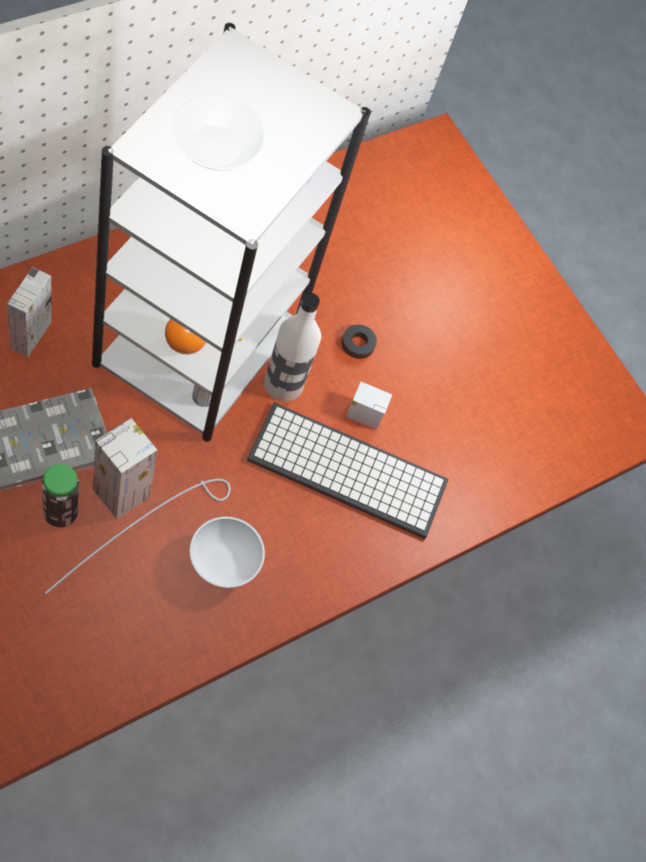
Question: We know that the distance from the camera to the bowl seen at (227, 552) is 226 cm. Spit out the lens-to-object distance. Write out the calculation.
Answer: Distance from the camera = 226.0 cm (given)
No estimate is needed, so the answer is 226.0 cm.
